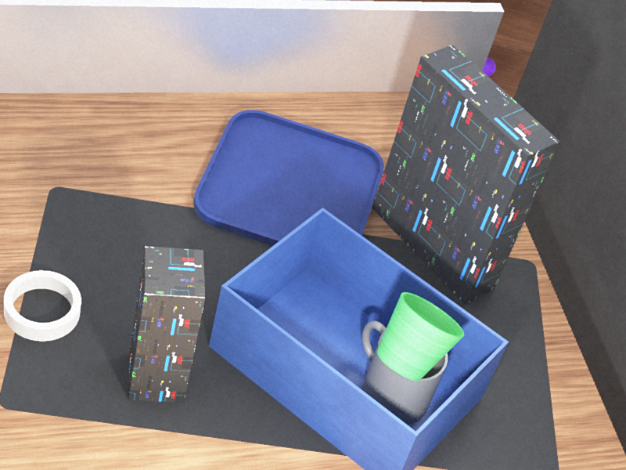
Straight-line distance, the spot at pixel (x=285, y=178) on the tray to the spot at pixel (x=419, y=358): 46 cm.
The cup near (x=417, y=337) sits 154 cm from the camera.
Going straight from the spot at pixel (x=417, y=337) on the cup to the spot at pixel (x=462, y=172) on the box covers 28 cm.
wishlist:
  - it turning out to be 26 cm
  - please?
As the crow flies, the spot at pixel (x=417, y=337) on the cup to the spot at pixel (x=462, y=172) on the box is 28 cm.
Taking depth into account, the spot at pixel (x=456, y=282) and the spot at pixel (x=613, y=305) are 26 cm apart.
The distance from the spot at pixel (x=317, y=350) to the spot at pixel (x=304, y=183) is 30 cm.
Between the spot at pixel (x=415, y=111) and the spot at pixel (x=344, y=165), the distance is 23 cm.
